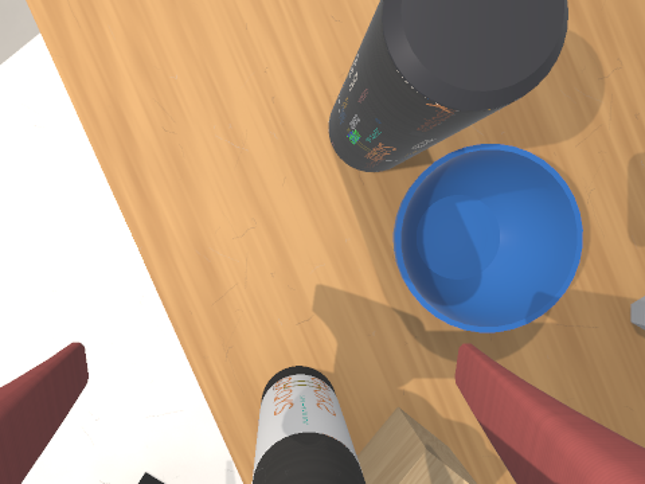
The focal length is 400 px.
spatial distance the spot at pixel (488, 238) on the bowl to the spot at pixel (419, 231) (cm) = 4
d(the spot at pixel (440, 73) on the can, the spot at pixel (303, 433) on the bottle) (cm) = 14
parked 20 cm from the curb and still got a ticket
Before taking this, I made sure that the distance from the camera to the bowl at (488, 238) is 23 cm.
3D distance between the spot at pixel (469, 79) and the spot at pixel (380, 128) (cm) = 4
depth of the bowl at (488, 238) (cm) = 23
